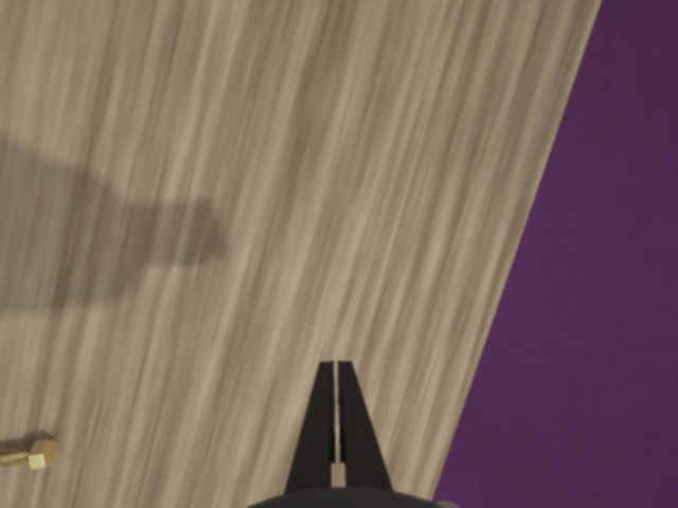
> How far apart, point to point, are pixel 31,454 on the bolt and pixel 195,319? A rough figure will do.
Looks like 10 cm.
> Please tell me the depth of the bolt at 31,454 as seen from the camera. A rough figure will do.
It's about 18 cm away.
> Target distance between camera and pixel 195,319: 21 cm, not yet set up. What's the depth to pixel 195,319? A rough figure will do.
Close to 20 cm.
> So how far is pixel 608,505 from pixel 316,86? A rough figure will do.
Around 51 cm, point to point.
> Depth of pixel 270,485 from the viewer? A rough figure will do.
It's about 22 cm away.
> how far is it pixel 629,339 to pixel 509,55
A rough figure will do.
My estimate is 39 cm.
